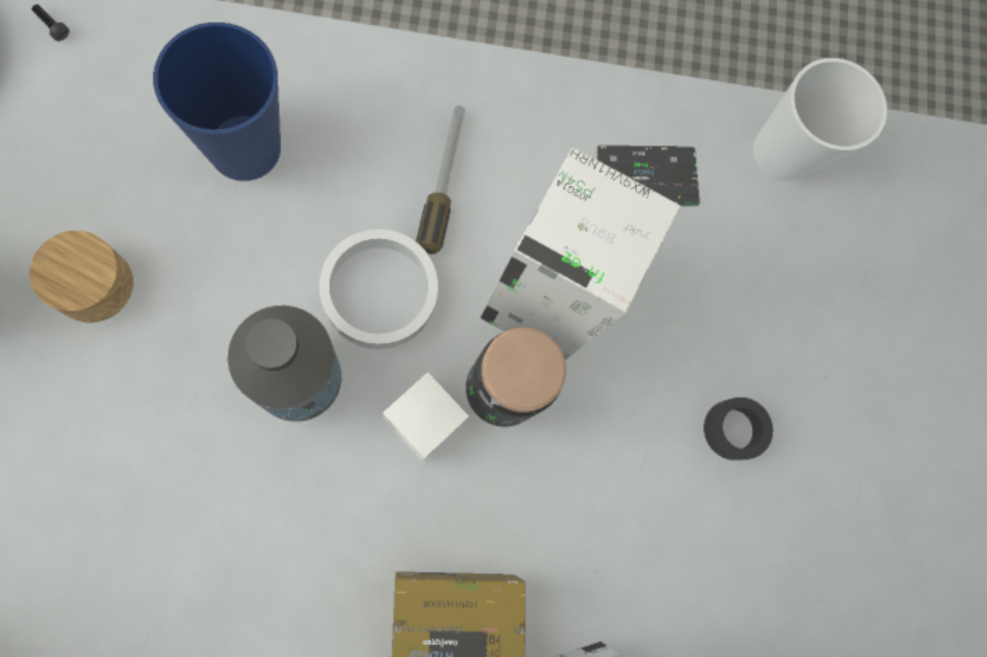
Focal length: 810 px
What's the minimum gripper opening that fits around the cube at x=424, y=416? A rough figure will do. about 5 cm
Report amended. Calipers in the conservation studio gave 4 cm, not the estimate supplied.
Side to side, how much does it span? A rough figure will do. 4 cm
